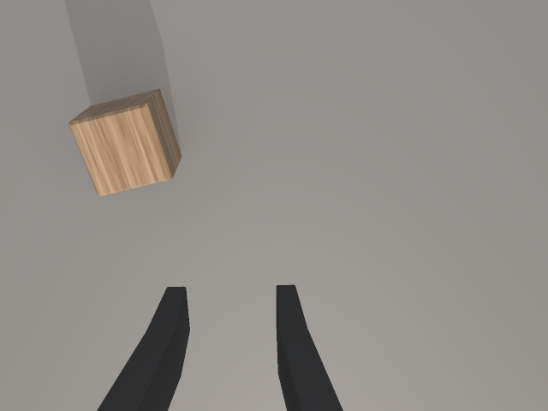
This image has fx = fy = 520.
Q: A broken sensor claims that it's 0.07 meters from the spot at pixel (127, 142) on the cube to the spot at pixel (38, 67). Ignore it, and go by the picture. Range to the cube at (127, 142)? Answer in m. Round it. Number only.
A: 0.19
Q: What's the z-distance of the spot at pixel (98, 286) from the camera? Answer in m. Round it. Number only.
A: 0.25
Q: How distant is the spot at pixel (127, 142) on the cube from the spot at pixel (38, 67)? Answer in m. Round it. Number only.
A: 0.06
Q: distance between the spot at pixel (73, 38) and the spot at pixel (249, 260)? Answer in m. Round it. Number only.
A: 0.12
